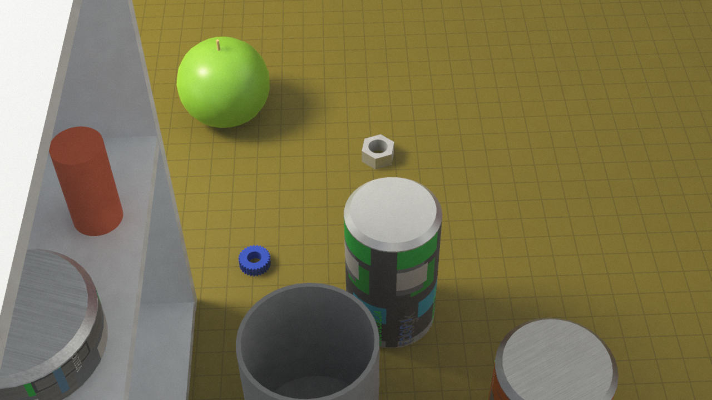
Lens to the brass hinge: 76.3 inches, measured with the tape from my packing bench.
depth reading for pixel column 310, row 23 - 39.7 inches
